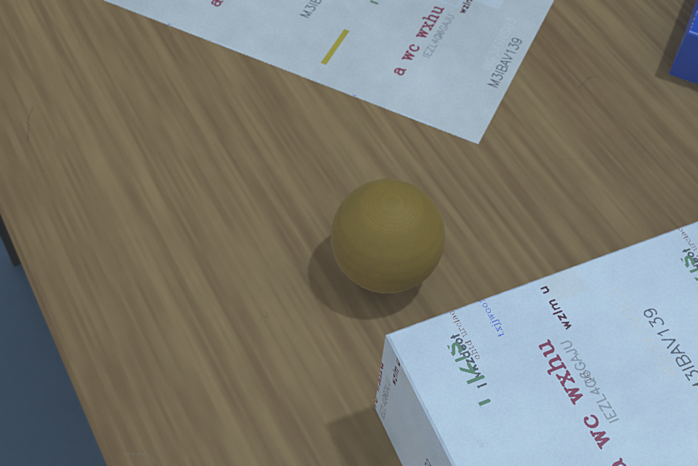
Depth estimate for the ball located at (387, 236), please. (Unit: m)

0.341 meters

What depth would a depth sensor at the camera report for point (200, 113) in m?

0.421 meters

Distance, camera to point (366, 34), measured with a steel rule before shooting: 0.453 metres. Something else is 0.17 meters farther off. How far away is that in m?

0.623 meters

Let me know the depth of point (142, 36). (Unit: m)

0.446 meters

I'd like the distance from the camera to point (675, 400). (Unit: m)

0.292 meters

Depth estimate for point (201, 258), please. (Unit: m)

0.378 meters

